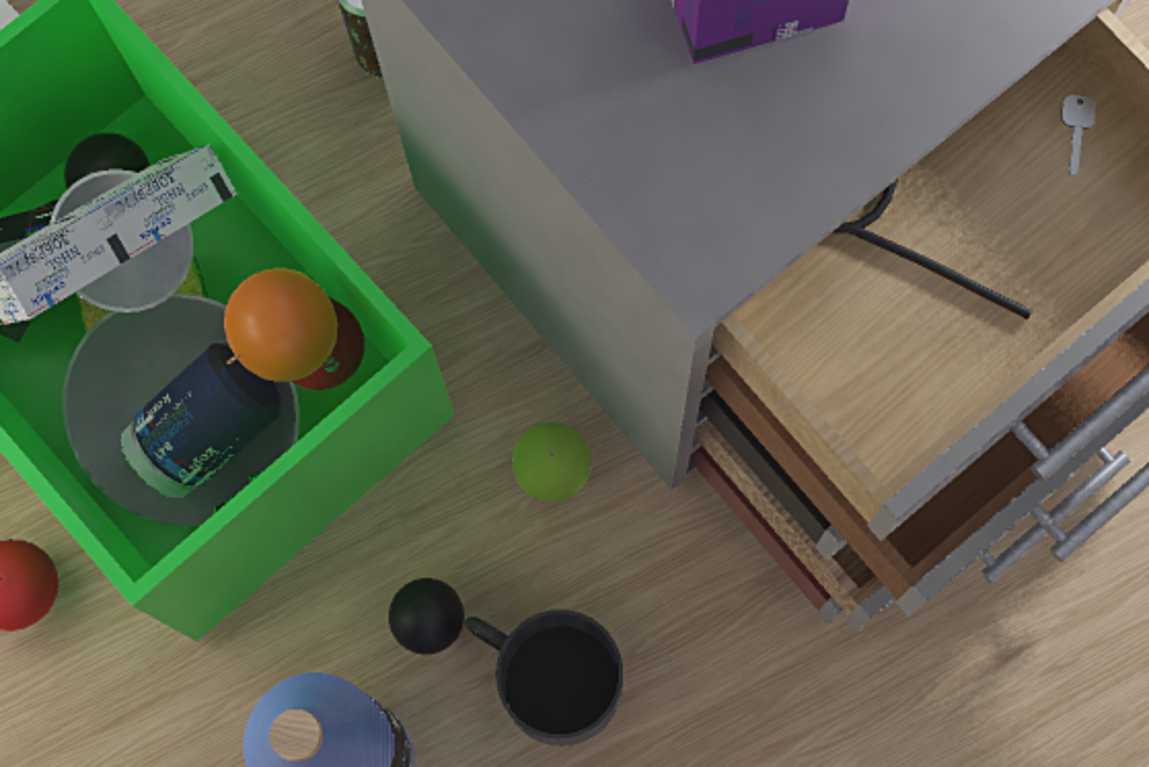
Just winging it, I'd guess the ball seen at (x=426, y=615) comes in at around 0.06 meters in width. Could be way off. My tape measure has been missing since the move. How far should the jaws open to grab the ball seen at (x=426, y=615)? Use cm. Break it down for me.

Depth ~ 152.1 cm
Endpoints: (389, 615), (463, 615)
Size in the image = 463 - 389 = 74 px
Focal length ~ 2060 px
Actual size = depth * size in the image / focal length = 152.1 * 74 / 2060 = 5.5 cm
